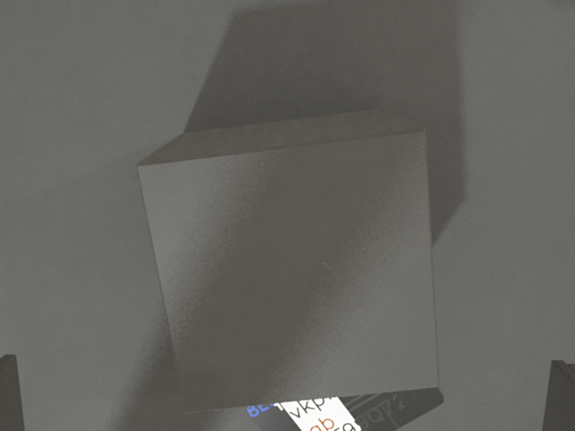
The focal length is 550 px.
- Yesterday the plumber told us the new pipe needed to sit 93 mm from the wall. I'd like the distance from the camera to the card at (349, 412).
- Around 279 mm.
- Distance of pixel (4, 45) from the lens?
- It's roughly 233 mm from the lens.
